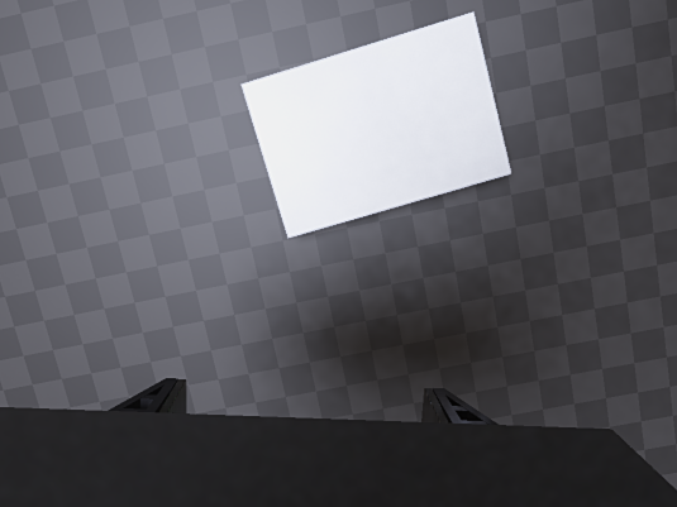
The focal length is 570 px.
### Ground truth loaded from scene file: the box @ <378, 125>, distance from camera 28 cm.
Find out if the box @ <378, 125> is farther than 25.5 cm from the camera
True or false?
true

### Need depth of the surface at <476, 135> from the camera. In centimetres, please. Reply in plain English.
Depth: 28.1 cm.

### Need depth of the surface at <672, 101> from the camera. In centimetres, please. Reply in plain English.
30.6 cm.

